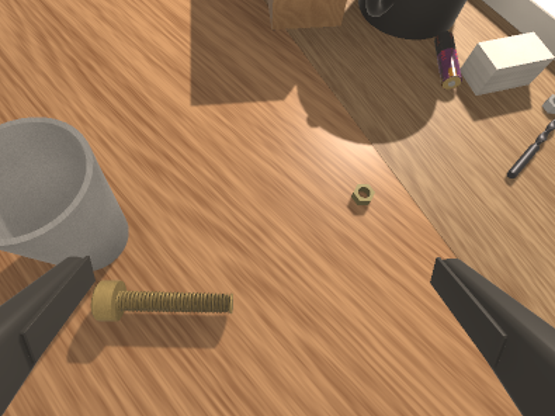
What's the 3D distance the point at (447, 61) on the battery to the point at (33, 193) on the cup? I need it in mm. approx. 309 mm
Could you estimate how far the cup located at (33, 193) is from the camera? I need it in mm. approx. 191 mm
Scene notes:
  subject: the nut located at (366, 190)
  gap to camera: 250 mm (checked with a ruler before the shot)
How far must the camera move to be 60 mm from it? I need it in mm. 190 mm
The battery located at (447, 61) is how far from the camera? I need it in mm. approx. 293 mm
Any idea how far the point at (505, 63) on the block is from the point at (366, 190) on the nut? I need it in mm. approx. 147 mm
